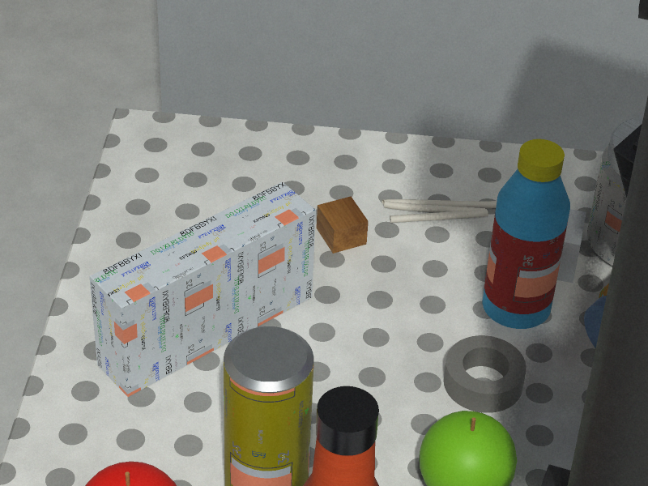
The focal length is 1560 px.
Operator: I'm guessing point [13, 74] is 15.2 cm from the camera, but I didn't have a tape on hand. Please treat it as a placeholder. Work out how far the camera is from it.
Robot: 239.3 cm
